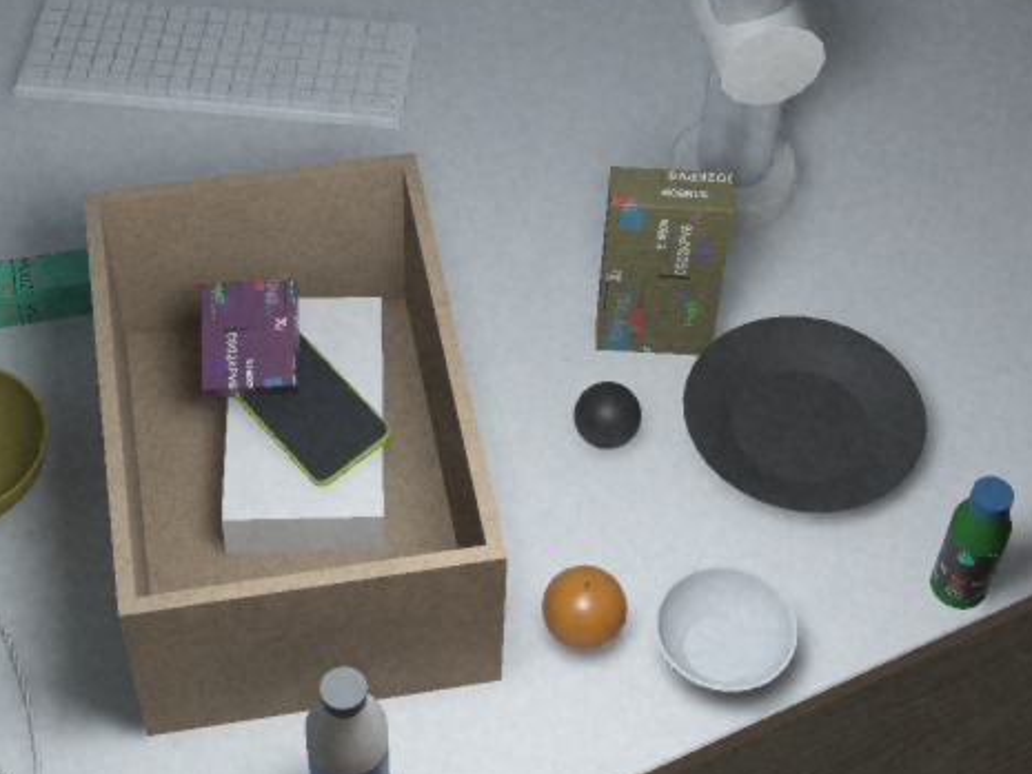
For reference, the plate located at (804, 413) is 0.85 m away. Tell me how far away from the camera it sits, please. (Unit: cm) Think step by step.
Distance from the camera: about 85.0 cm, as given
So the depth is 85.0 cm.
